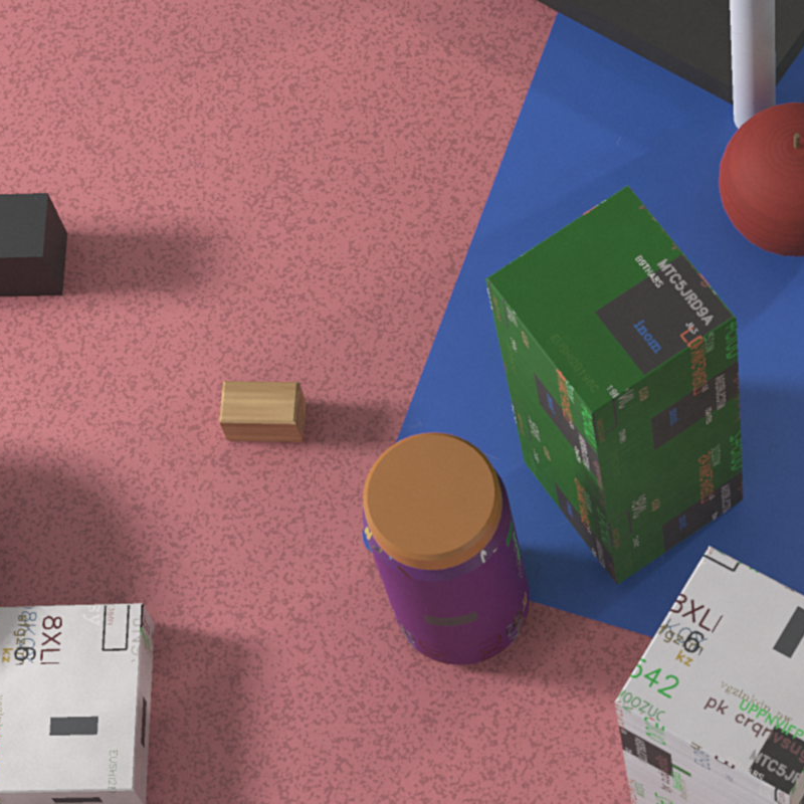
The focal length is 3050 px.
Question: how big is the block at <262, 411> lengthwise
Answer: 3.9 cm

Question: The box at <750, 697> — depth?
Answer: 114.1 cm

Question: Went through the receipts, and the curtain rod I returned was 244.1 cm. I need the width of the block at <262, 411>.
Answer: 2.7 cm

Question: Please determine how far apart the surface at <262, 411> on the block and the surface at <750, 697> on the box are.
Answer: 34.2 cm

